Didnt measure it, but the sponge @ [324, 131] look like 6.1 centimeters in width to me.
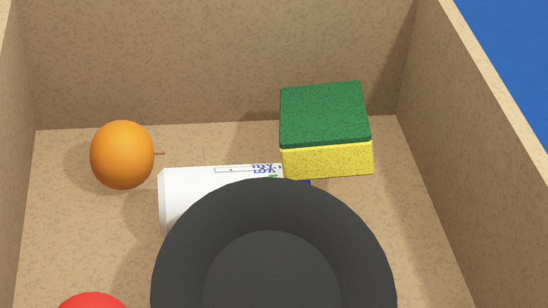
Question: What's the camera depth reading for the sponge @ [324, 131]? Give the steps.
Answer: Real size ≈ 7.4 cm
Edge pixels: (279, 135), (369, 126)
Size in pixels = sqrt((369 - 279)^2 + (135 - 126)^2) = 90 px
Focal length ≈ 790 px
Depth = focal length * real size / size in pixels = 790 * 7.4 / 90 = 65.0 cm
